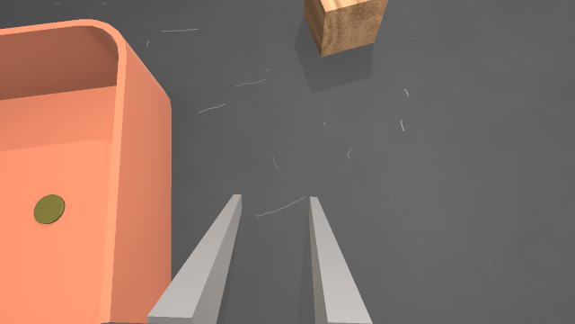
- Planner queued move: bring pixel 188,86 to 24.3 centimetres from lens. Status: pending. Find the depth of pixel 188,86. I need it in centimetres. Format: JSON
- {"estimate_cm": 22.3}
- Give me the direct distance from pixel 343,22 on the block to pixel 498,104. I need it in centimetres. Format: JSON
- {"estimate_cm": 12.3}
